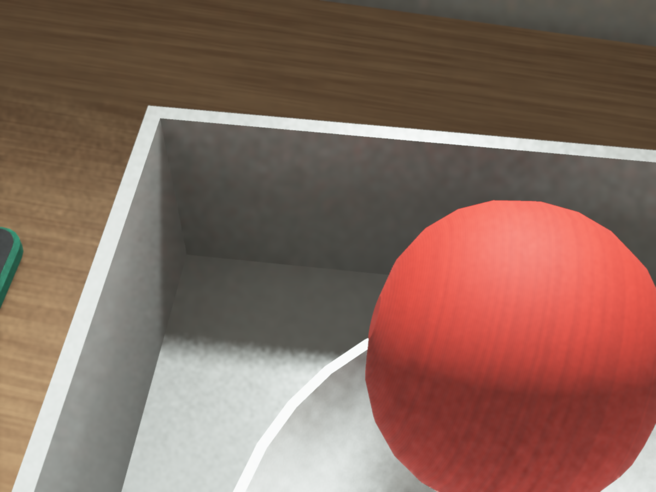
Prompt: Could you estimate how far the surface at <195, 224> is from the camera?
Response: 33.2 centimetres.

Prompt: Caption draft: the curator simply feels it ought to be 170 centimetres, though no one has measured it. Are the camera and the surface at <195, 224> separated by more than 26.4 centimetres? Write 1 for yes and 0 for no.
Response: 1

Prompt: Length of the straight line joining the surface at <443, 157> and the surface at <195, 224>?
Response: 9.8 centimetres.

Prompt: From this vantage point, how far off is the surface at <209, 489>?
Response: 28.9 centimetres.

